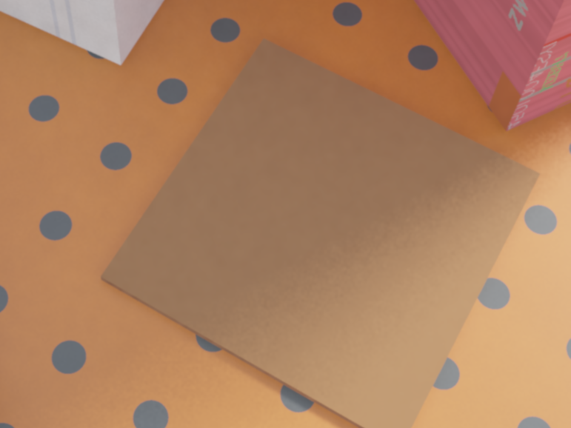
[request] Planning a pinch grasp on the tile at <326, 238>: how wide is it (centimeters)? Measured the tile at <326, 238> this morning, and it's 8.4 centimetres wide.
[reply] The width across the tile at <326, 238> works out to 8.4 centimetres.
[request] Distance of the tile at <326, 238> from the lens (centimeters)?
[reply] The tile at <326, 238> has a depth from the camera of 30.7 centimetres.
